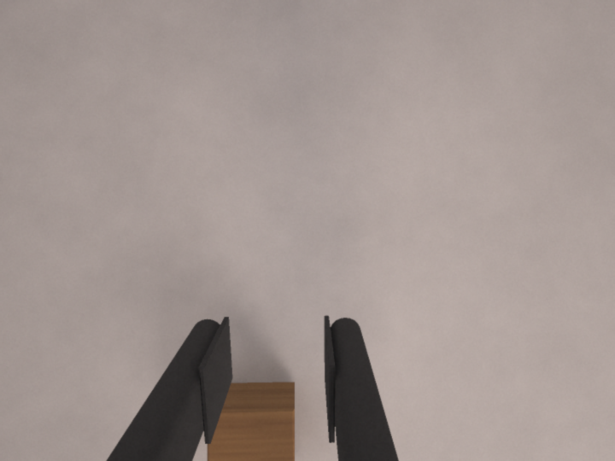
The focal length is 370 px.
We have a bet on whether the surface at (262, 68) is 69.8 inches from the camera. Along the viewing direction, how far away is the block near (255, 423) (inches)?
7.9 inches

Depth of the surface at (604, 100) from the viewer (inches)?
10.8 inches

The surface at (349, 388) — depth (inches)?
3 inches

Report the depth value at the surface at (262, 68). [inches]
10.5 inches

